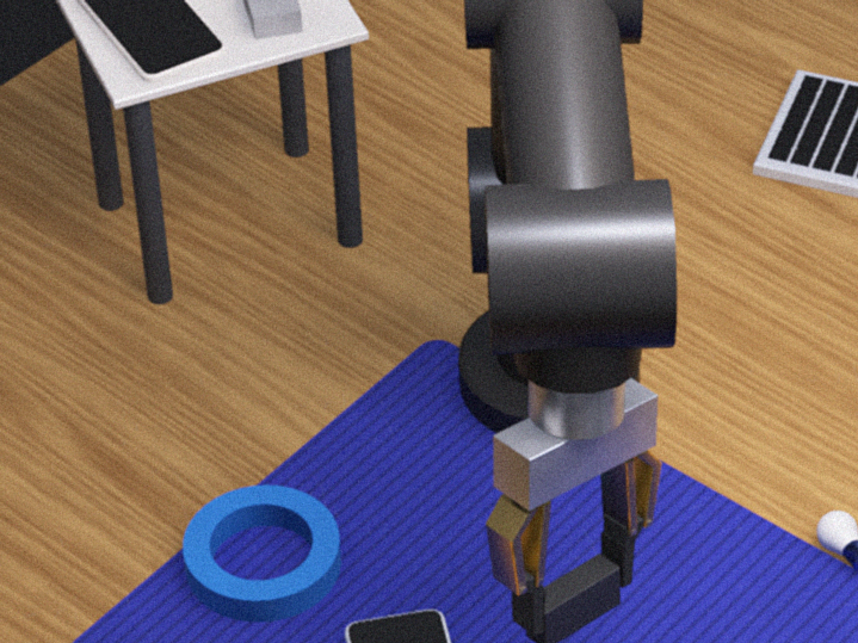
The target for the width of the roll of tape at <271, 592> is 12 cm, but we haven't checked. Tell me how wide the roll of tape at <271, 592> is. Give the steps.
Depth ≈ 240.4 cm
Edge pixels: (184, 561), (339, 545)
Span in pixels = √((339 - 184)² + (561 - 545)²) = 156 px
Focal length ≈ 3290 px
Real span = depth · span in pixels / focal length = 240.4 · 156 / 3290 = 11.4 cm
